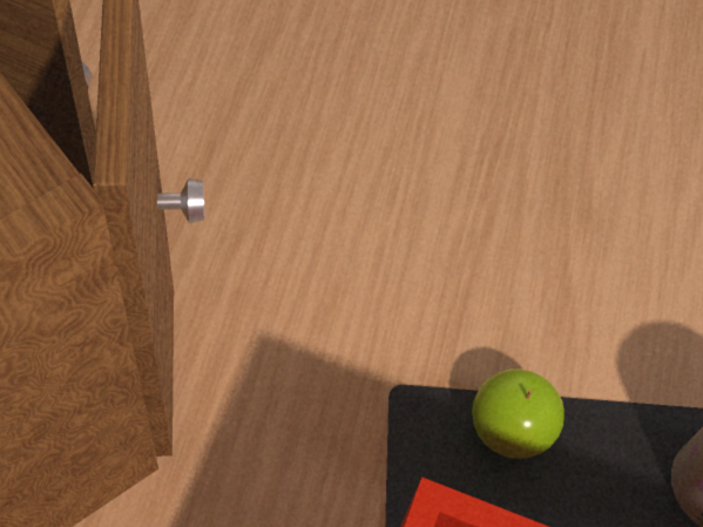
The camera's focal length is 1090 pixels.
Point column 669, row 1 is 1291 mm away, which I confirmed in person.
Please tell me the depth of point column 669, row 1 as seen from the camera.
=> The answer is 1291 mm.
